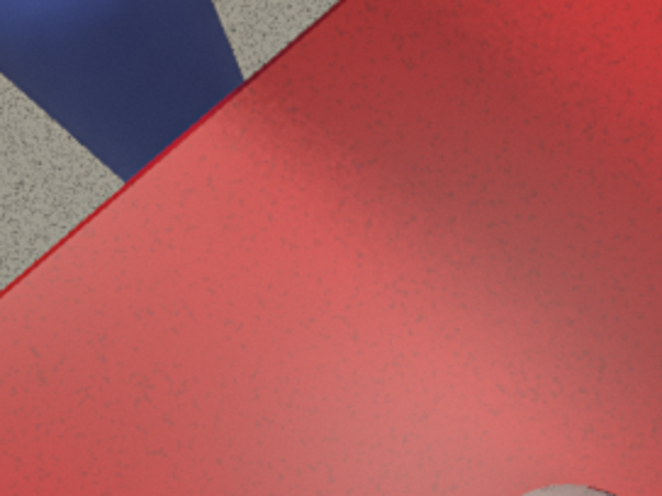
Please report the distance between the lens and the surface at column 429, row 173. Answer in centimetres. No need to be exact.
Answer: Roughly 34 cm.
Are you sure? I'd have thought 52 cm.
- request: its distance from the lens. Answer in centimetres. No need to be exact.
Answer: Roughly 34 cm.
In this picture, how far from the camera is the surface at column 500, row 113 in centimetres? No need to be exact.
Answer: Roughly 34 cm.
